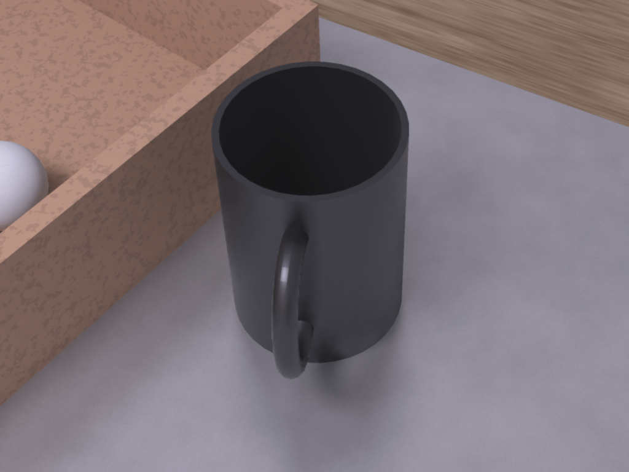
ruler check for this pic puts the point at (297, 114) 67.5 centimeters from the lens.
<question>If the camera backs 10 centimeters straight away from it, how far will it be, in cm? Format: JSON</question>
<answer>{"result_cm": 77.5}</answer>
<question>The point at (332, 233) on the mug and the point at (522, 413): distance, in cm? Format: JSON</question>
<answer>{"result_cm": 16.6}</answer>
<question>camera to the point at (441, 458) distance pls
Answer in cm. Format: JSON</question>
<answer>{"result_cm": 65}</answer>
